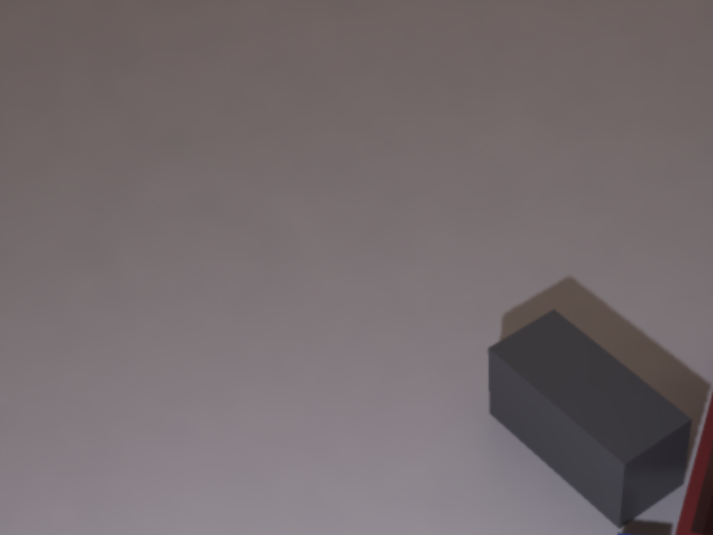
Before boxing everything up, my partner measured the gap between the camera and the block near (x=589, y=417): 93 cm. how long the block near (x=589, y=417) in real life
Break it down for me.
Distance ~ 93.0 cm, as given
Endpoints: (504, 340), (673, 490)
Span in the image = sqrt((673 - 504)**2 + (490 - 340)**2) = 226 px
Focal length ~ 1430 px
Real span = distance * span in the image / focal length = 93.0 * 226 / 1430 = 14.7 cm
